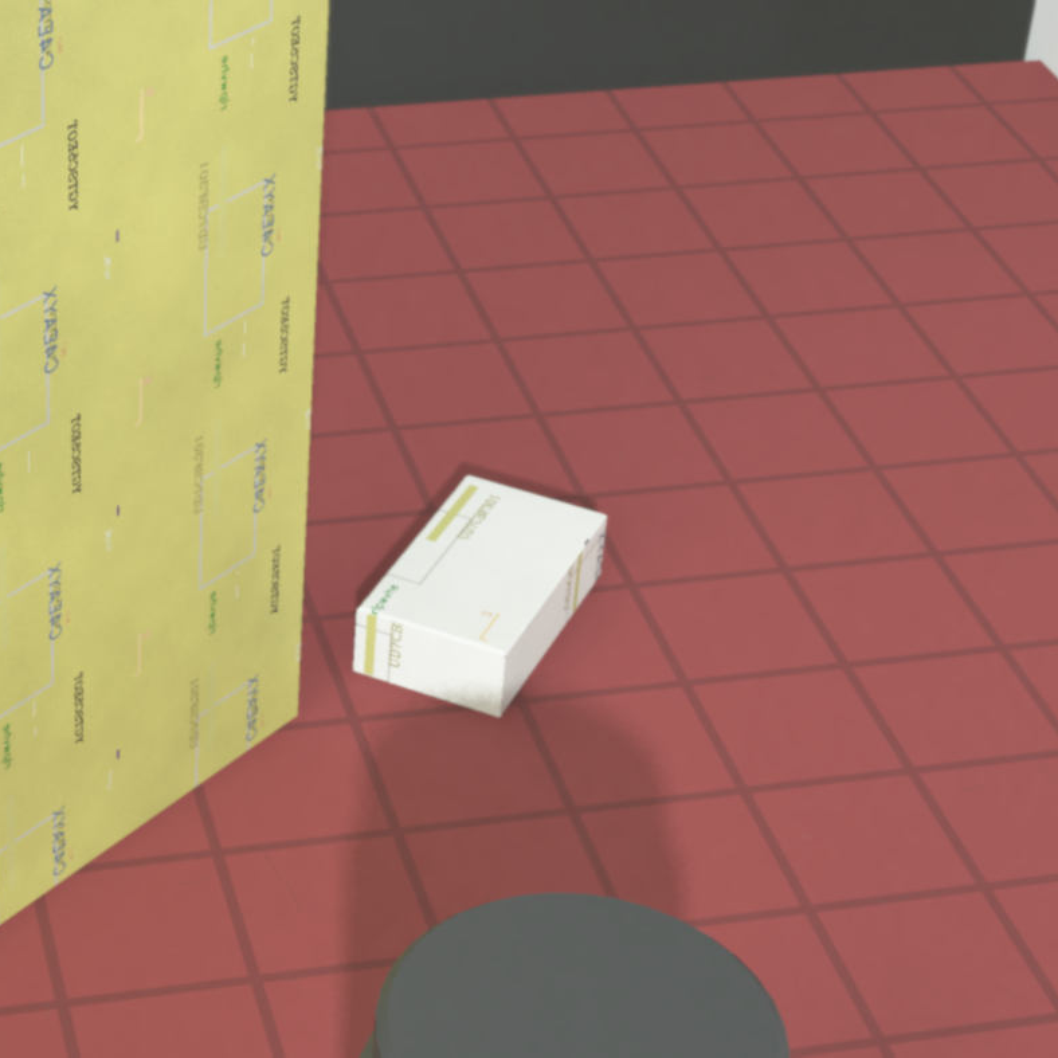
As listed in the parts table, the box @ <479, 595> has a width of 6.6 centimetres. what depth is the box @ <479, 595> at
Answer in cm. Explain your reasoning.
Physical span = 6.6 cm (your figure)
Opposite edges: (411, 544), (551, 643)
Apparent span = sqrt((551 - 411)^2 + (643 - 544)^2) = 171 px
Focal length ≈ 2860 px
Depth = focal length * physical span / apparent span = 2860 * 6.6 / 171 = 110.4 cm
